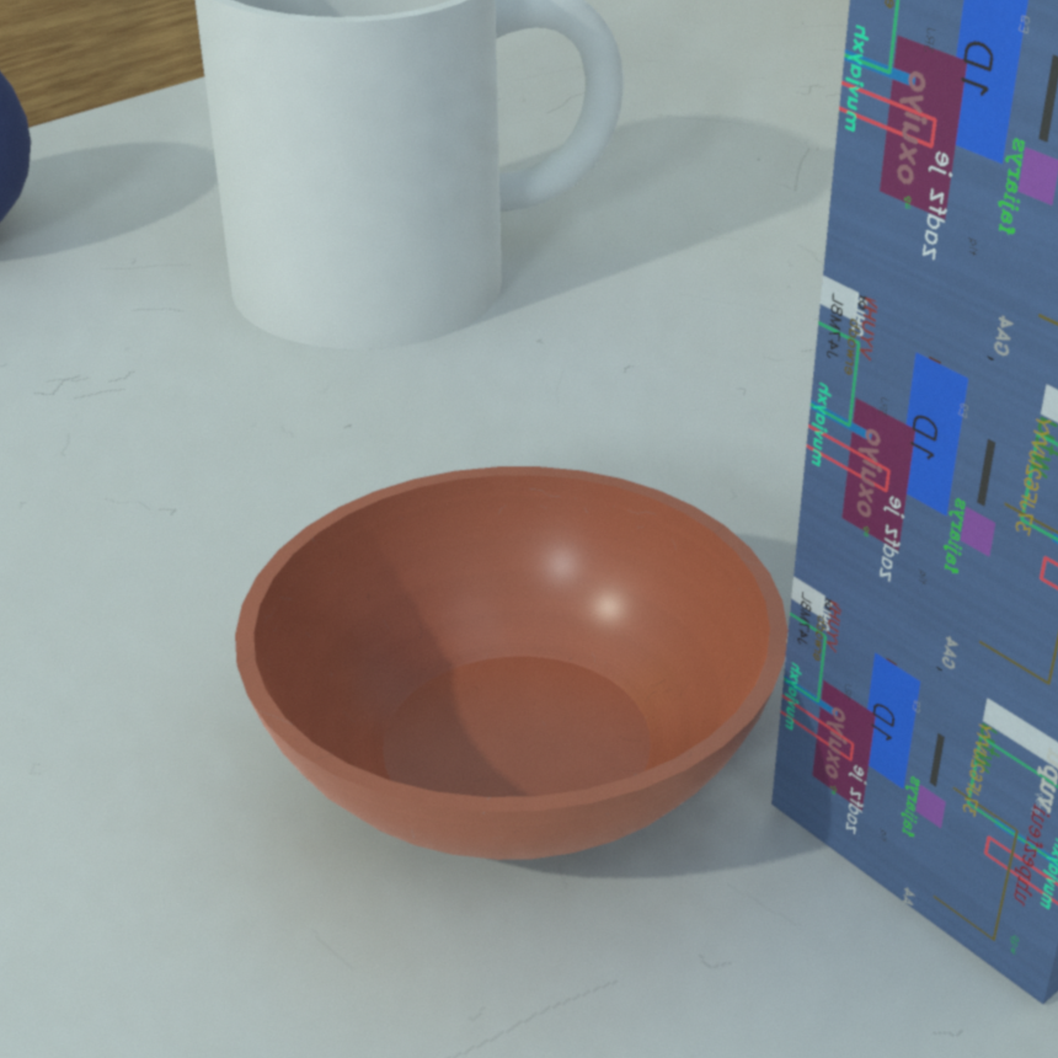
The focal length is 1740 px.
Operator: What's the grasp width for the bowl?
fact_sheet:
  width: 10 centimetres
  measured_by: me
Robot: 10 centimetres
